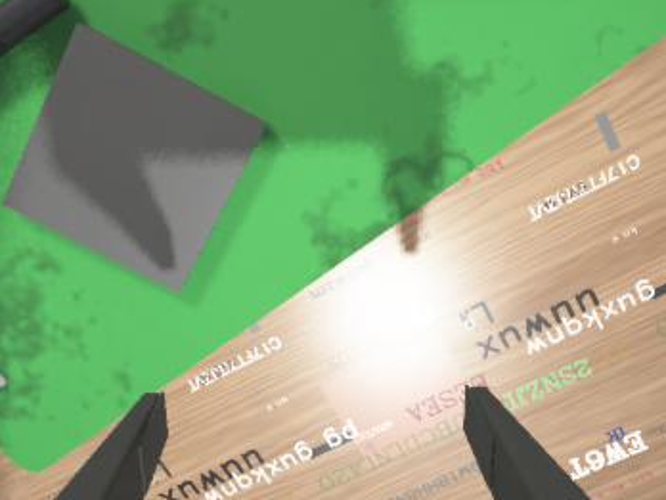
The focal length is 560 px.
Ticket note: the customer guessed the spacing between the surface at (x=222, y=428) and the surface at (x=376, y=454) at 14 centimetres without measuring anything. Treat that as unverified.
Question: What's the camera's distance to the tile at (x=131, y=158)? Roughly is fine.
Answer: Somewhere near 21 centimetres.

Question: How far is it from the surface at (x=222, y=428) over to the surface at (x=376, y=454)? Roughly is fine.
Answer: roughly 7 centimetres

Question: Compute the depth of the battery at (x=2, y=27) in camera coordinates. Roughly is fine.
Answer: Roughly 19 centimetres from the viewpoint.

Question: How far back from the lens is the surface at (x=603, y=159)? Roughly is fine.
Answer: It's roughly 22 centimetres from the lens.

